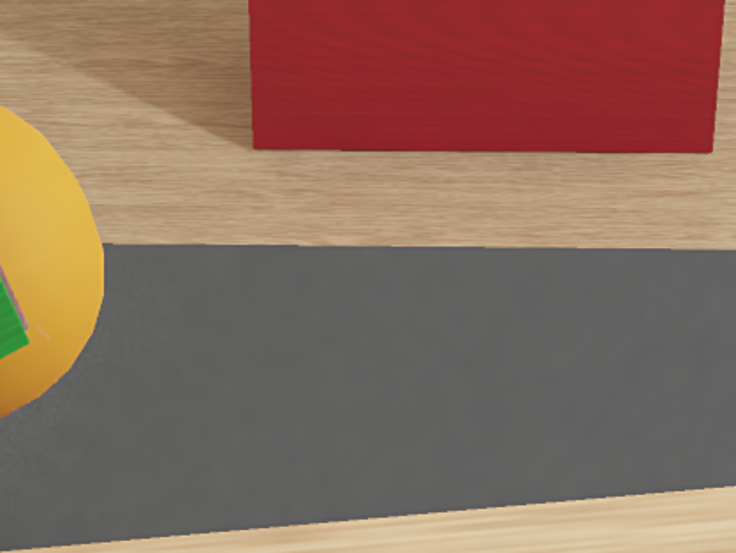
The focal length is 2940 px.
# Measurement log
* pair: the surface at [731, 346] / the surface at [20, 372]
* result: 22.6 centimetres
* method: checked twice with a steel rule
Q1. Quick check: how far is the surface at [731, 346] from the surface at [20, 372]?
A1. 22.6 centimetres.

